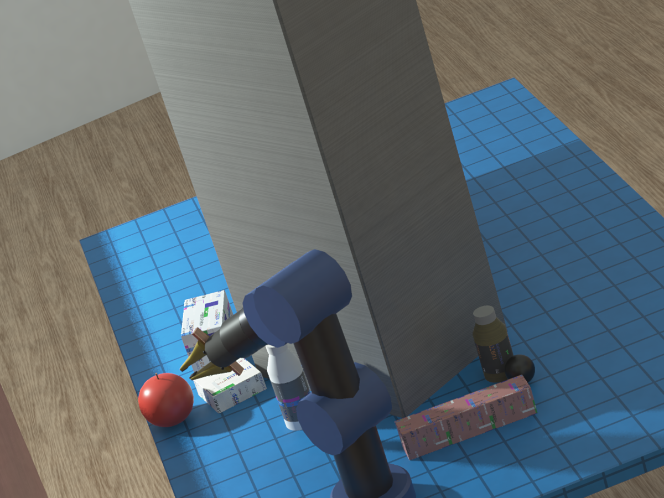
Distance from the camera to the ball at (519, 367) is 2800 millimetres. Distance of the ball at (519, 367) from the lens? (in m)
2.8
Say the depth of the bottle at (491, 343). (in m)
2.82
